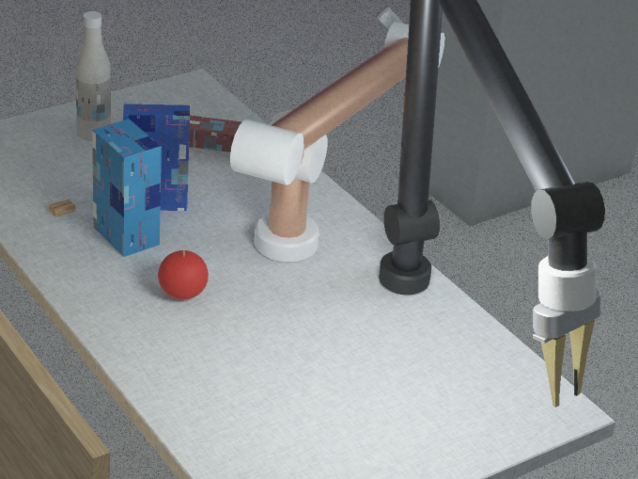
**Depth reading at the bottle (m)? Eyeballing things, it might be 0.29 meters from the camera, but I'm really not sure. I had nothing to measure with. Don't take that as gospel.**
2.66

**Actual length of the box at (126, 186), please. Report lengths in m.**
0.21

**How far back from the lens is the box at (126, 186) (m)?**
2.37

